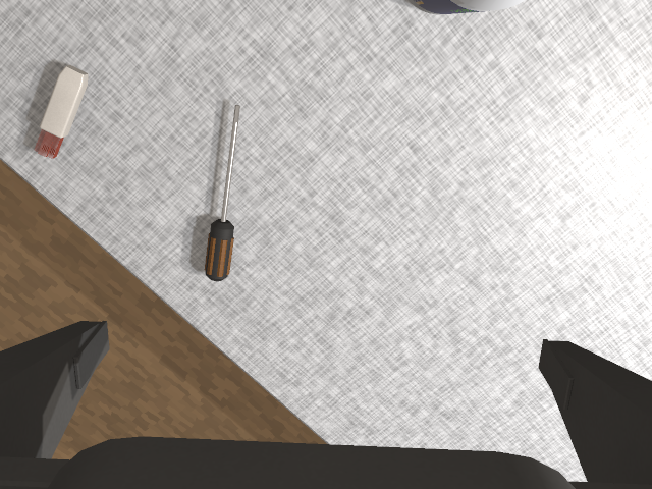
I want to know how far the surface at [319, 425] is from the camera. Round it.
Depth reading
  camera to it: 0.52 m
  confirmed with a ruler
The depth of the surface at [319, 425] is 0.52 m.

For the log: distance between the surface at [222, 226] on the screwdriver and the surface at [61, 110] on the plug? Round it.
Taking depth into account, the surface at [222, 226] on the screwdriver and the surface at [61, 110] on the plug are 0.13 m apart.

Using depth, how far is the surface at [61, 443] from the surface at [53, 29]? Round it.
Measured in 3D, the distance from the surface at [61, 443] to the surface at [53, 29] is 1.39 m.

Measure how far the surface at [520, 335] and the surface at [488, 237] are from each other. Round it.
The 3D distance between the surface at [520, 335] and the surface at [488, 237] comes to 0.09 m.

